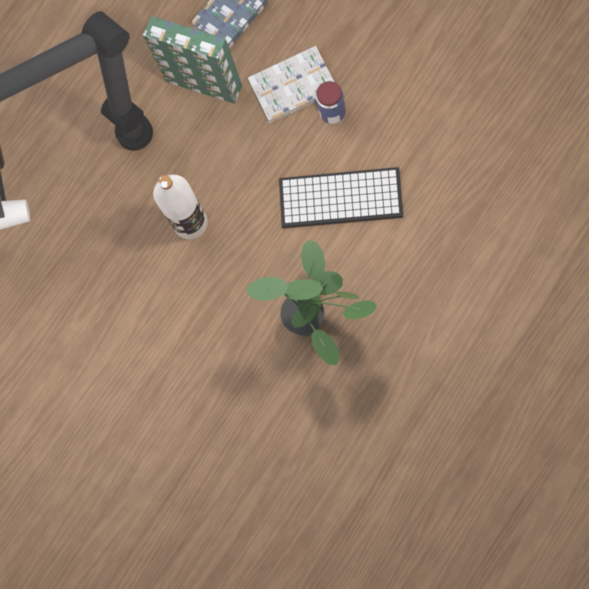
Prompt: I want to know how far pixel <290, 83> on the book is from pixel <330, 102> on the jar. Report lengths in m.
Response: 0.18

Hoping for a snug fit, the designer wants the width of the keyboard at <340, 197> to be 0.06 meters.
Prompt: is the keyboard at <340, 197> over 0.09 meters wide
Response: Yes.

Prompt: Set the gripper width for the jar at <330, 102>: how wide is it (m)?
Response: 0.07

